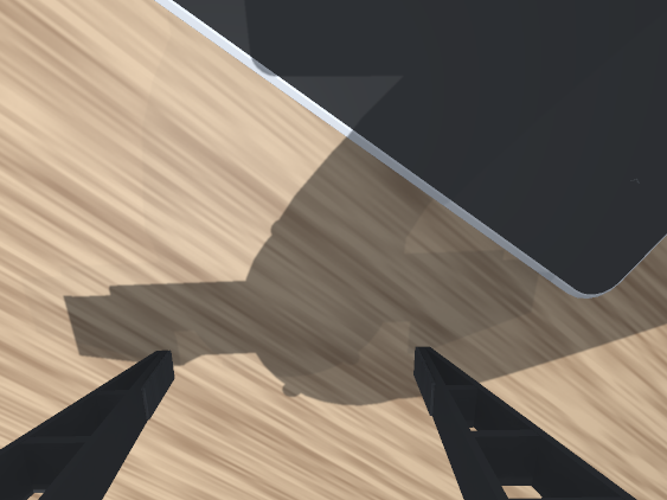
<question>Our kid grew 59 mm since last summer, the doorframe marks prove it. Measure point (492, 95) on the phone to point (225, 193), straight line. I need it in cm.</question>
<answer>6.7</answer>
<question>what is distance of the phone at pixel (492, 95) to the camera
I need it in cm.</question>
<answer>9.2</answer>
